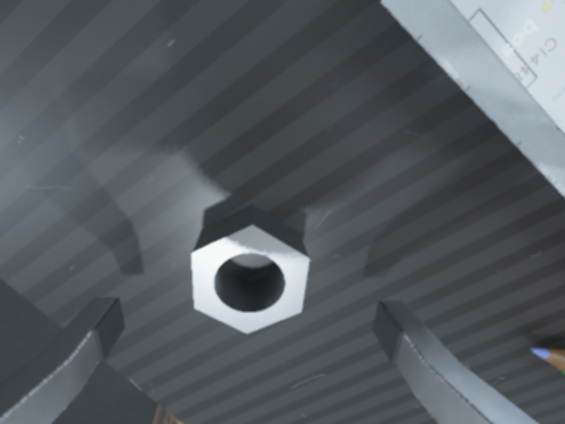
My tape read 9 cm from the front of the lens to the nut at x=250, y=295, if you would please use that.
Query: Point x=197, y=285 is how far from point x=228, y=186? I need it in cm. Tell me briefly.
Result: 3 cm
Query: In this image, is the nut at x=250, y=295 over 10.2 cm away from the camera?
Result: no
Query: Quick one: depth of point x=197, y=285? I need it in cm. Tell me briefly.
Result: 7.7 cm.
